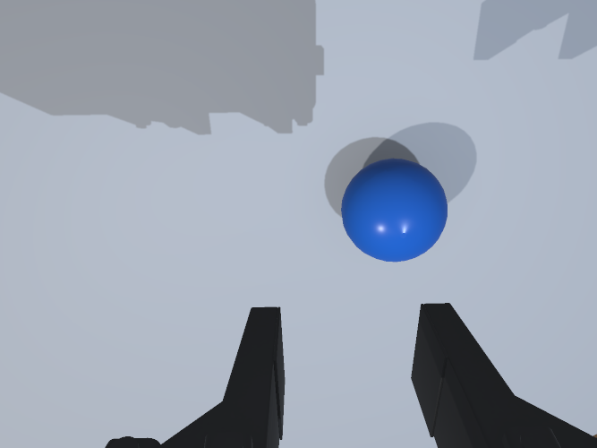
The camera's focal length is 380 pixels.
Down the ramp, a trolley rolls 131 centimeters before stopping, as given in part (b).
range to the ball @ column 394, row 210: 18 centimeters
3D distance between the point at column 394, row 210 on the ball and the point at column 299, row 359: 18 centimeters
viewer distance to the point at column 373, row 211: 18 centimeters
